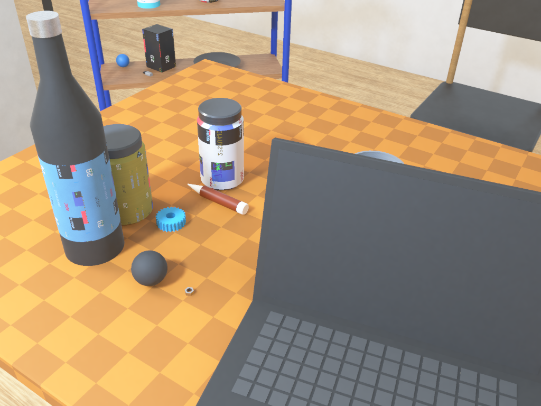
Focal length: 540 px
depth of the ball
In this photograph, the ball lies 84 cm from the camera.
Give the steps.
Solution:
Distance ~ 84.0 cm (your figure)
There's nothing to calculate: the depth is 84.0 cm.
